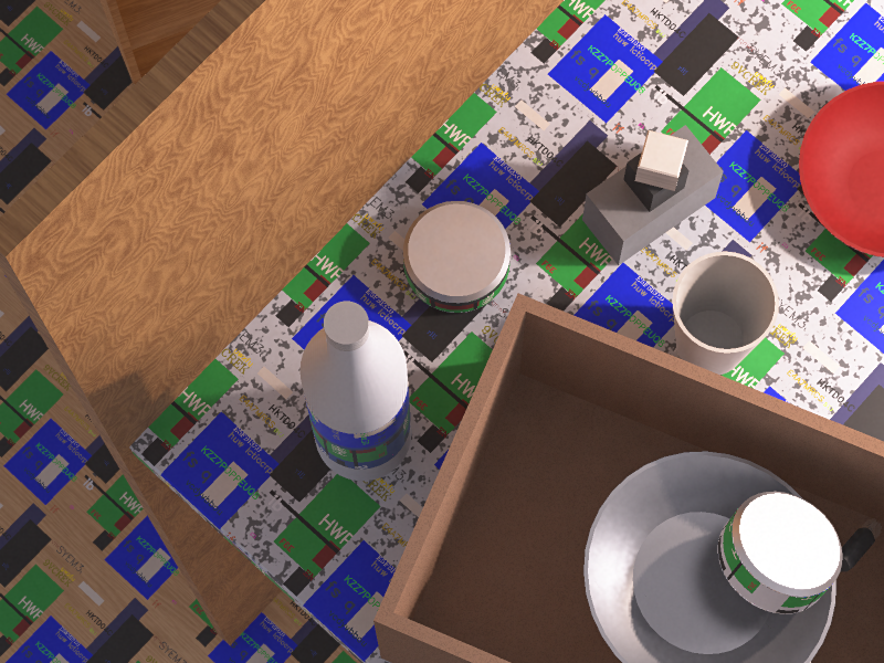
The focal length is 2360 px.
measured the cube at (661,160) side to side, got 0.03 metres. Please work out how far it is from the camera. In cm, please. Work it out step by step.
Physical size ≈ 3.0 cm (as stated)
Edges: (640, 155), (681, 165)
Size in pixels = √((681 − 640)² + (165 − 155)²) = 42 px
Distance = focal length × physical size ÷ size in pixels = 2360 × 3.0 ÷ 42 = 168.6 cm
